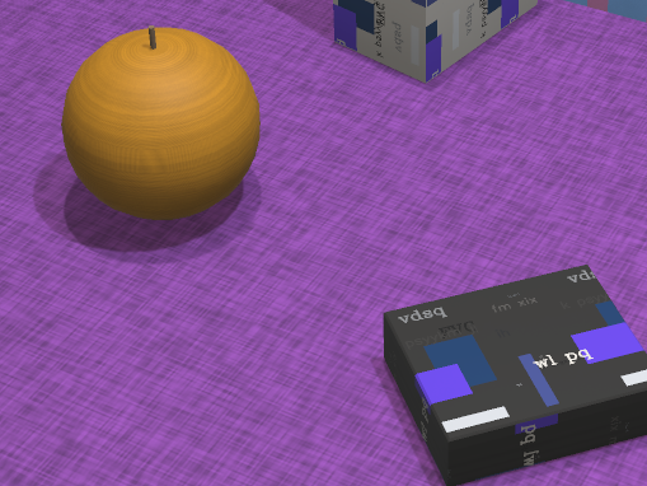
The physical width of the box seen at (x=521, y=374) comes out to 9 centimetres.
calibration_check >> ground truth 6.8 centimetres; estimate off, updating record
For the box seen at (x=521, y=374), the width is 6.8 centimetres.
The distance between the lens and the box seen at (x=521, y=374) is 48.7 centimetres.
